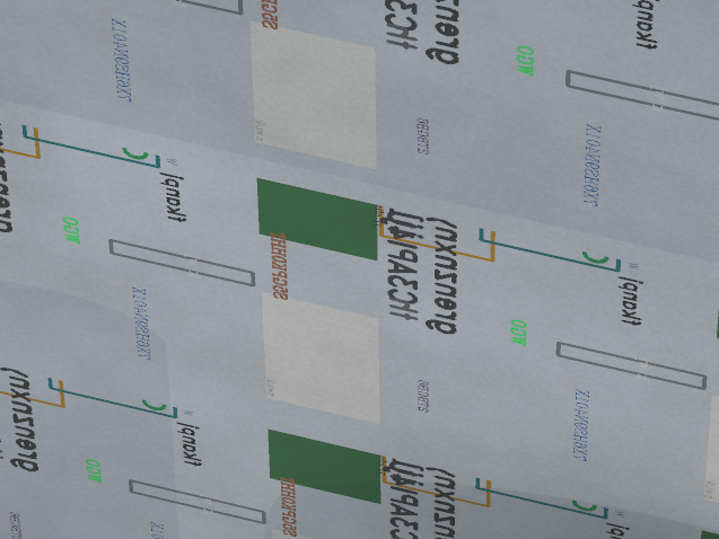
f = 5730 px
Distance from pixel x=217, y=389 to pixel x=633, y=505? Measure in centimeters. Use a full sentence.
Going straight from pixel x=633, y=505 to pixel x=217, y=389 covers 8 cm.

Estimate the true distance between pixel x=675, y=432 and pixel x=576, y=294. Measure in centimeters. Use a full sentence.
The direct distance between pixel x=675, y=432 and pixel x=576, y=294 works out to 4 cm.

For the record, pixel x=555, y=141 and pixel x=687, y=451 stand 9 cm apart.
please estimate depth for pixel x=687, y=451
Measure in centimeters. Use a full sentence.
Along the camera's viewing axis, pixel x=687, y=451 is 101 cm out.

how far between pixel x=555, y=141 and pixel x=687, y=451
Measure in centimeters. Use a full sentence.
Going straight from pixel x=555, y=141 to pixel x=687, y=451 covers 9 cm.

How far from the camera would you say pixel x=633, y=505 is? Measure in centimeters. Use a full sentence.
Pixel x=633, y=505 has a depth from the camera of 103 cm.

